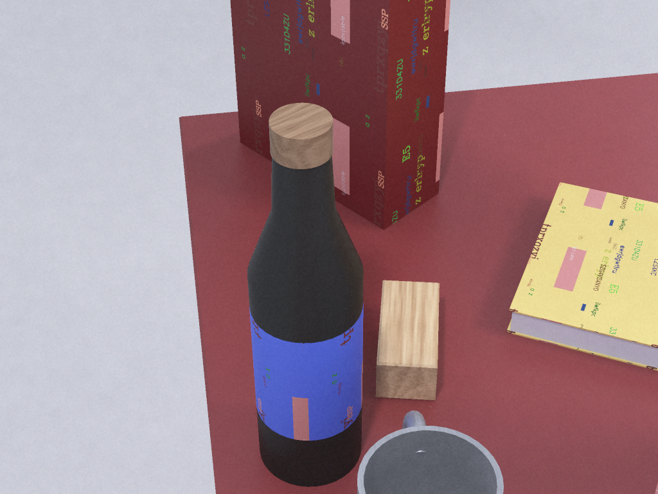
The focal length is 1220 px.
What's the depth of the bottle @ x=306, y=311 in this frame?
604 mm
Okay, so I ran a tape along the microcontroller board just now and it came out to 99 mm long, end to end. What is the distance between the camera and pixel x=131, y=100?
2413 mm
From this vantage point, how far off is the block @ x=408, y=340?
739 mm
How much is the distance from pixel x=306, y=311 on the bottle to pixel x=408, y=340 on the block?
149 mm
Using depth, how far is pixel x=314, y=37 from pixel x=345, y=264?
261 mm
